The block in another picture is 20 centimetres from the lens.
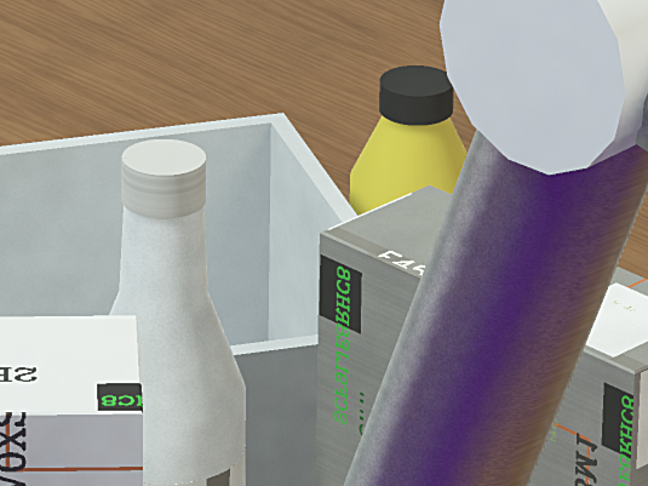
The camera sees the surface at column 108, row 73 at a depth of 265 centimetres.
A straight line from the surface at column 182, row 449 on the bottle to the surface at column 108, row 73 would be 62 centimetres long.
